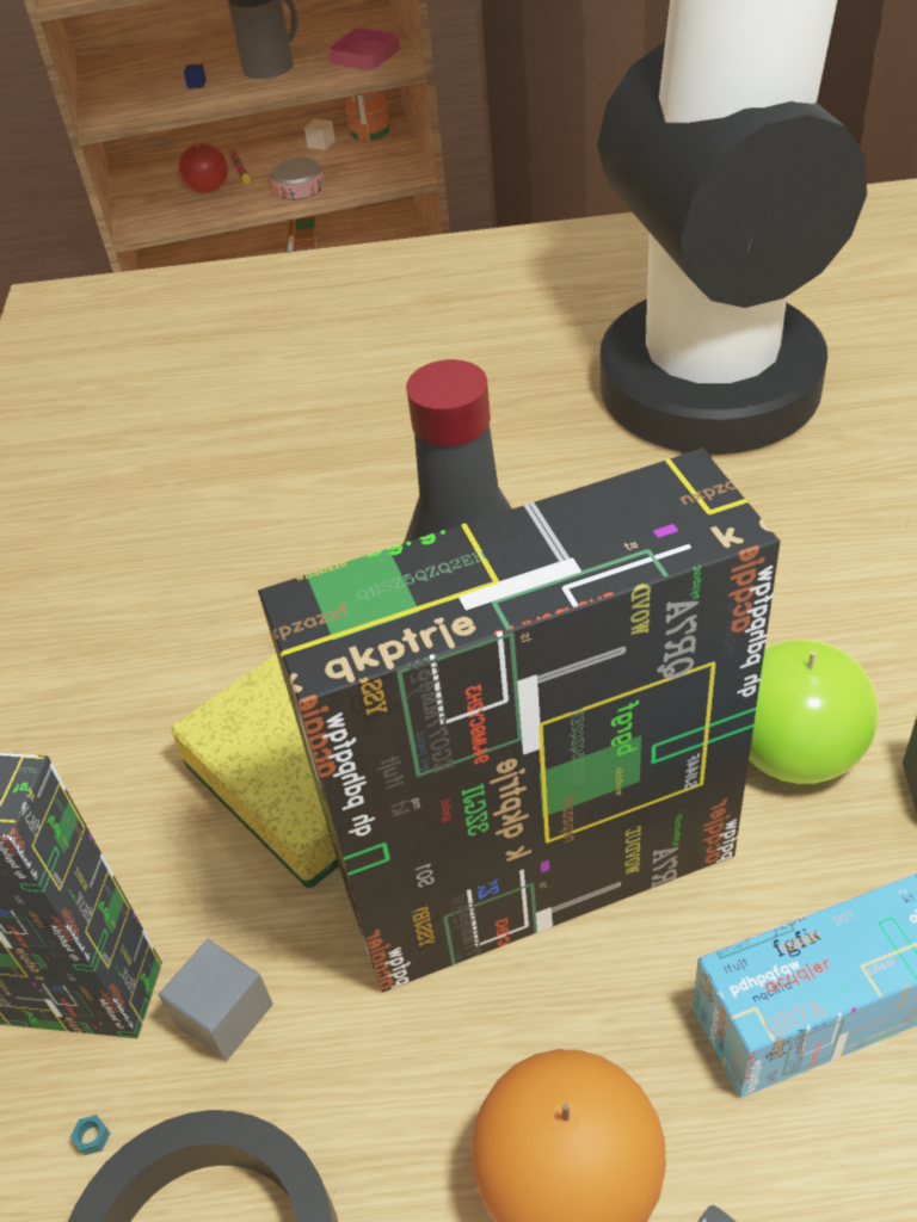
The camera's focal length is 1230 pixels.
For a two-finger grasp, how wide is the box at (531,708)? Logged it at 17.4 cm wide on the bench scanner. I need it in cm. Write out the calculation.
Real size: about 17.4 cm, as given
Answer: 17.4 cm
